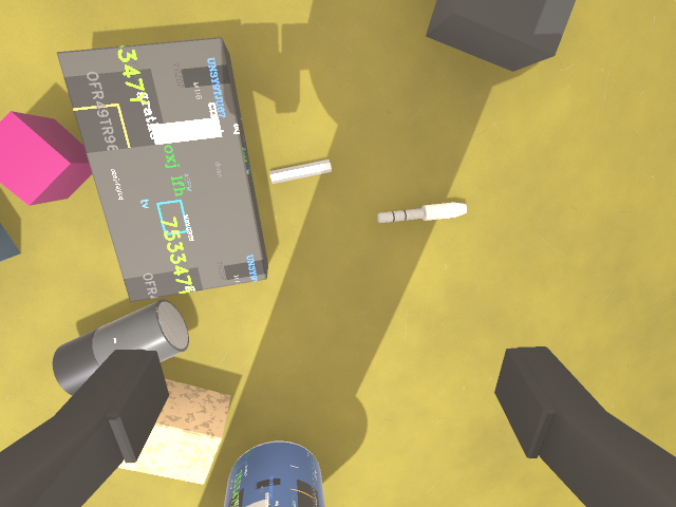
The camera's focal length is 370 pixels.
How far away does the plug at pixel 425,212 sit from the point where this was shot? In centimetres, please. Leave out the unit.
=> 23.2
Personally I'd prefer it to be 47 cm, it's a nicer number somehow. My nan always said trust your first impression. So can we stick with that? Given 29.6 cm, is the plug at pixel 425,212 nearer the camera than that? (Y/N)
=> Y
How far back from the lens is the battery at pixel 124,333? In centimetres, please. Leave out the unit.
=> 20
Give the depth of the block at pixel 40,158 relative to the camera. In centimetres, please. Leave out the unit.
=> 17.1
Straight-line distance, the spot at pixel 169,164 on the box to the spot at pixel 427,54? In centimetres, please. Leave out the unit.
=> 15.7
